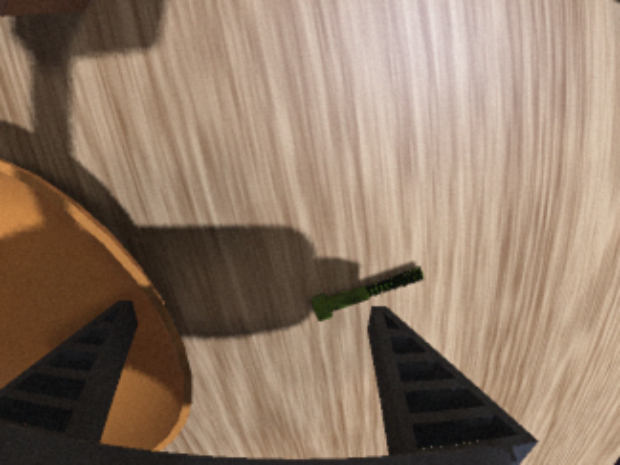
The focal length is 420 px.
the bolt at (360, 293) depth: 15.5 centimetres.
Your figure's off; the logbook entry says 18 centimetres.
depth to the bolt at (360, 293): 18 centimetres.
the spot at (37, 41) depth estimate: 12.3 centimetres.
